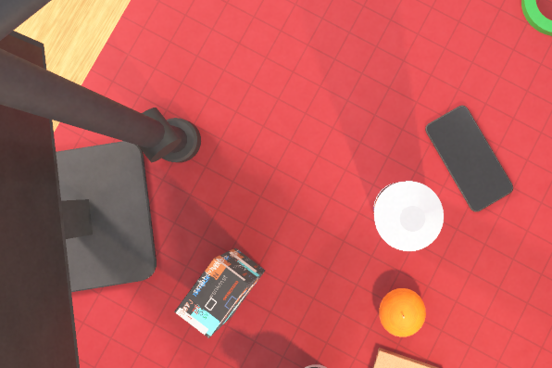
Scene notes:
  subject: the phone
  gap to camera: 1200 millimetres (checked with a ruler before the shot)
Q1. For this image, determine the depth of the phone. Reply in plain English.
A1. The camera is 1200 millimetres from the phone.

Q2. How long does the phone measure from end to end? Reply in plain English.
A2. 161 millimetres end to end.

